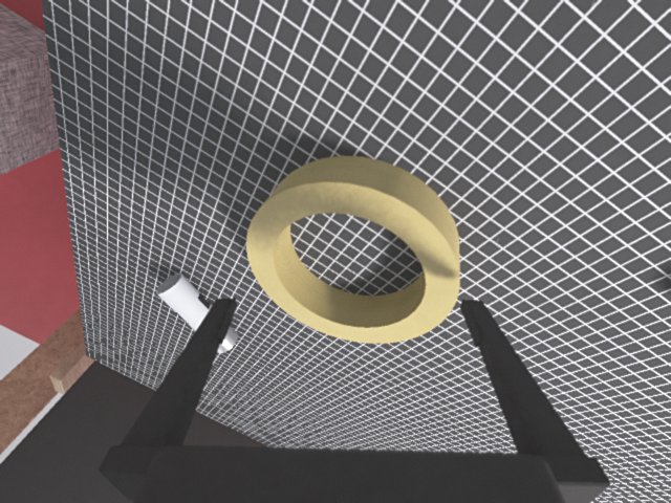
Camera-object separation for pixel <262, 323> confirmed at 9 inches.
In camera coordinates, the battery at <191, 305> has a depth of 8.3 inches.
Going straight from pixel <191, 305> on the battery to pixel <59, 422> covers 14.6 inches.
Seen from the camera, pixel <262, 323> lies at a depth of 9 inches.
